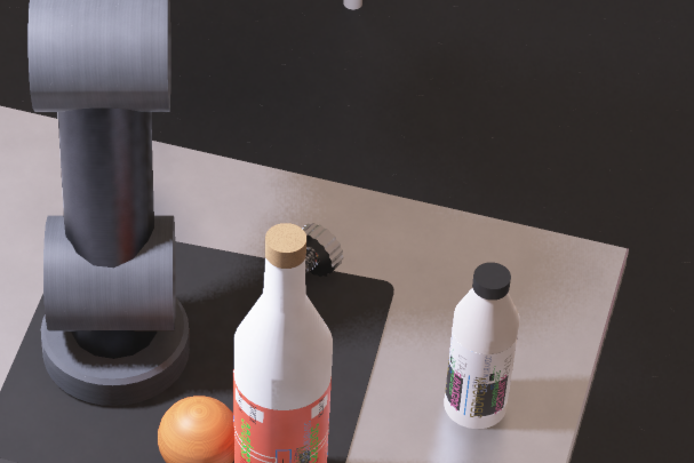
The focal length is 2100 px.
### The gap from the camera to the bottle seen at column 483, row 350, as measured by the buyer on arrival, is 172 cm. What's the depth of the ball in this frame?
171 cm

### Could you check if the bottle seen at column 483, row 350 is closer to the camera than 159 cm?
no

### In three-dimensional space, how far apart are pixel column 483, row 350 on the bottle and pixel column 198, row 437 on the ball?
24 cm

